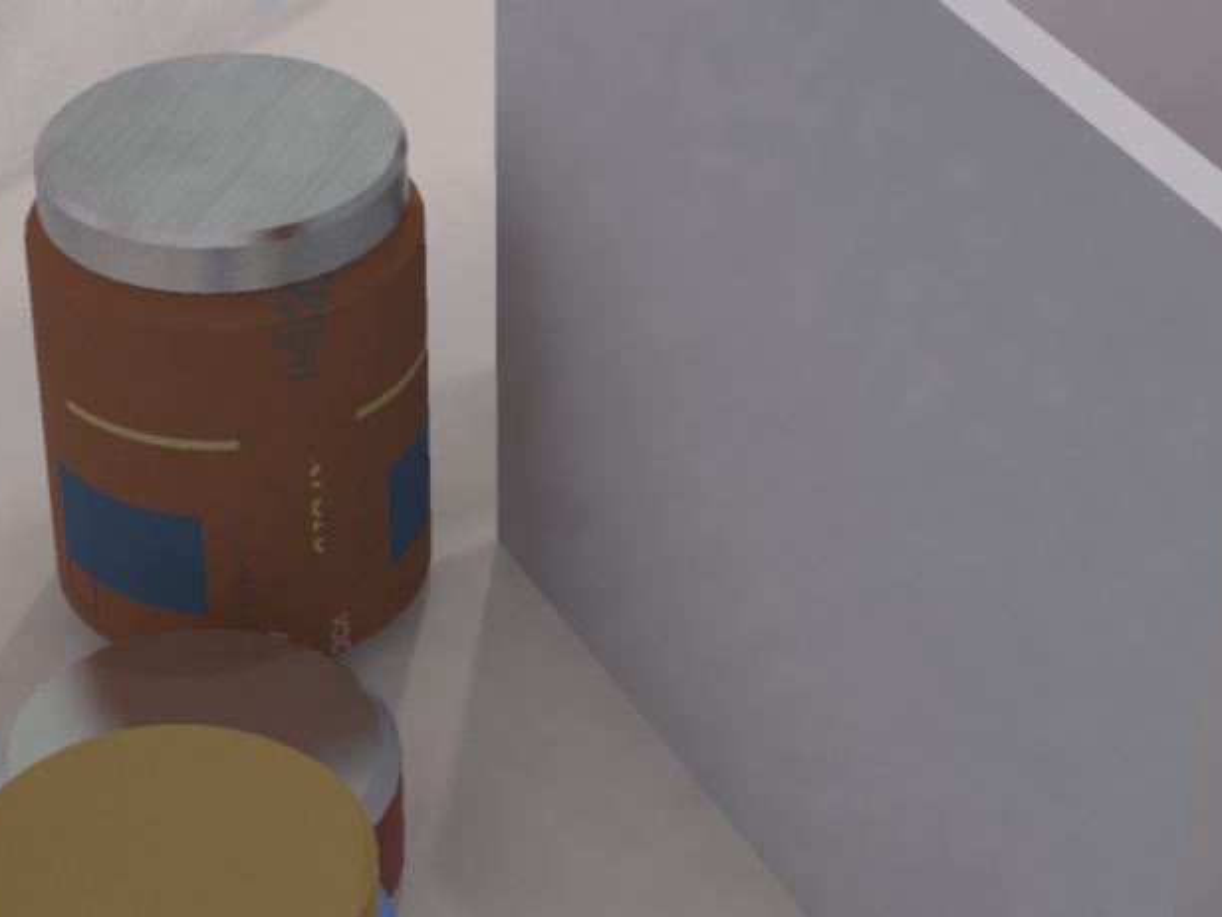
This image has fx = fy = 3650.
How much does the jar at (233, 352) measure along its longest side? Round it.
13 centimetres
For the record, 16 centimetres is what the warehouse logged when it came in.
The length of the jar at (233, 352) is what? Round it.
16 centimetres
